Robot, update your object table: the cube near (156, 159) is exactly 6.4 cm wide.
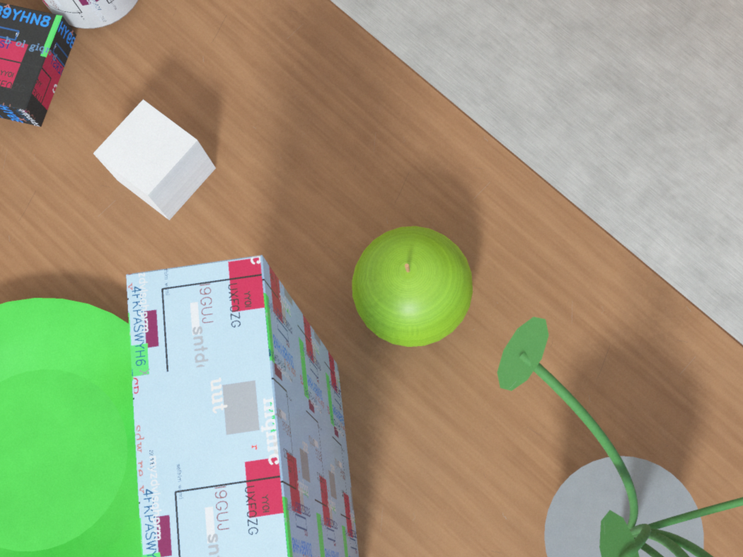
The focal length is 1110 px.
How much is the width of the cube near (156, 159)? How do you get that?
Physical size = 6.4 cm (your figure)
There's nothing to calculate: the width is 6.4 cm.
